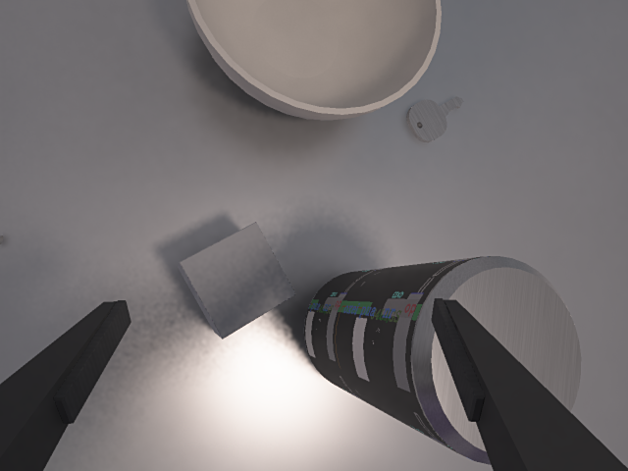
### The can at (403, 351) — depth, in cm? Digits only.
13.9

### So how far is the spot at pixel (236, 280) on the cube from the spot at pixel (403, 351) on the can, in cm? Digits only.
8.8

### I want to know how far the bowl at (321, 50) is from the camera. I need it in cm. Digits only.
26.5

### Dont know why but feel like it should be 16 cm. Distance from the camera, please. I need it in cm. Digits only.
26.5

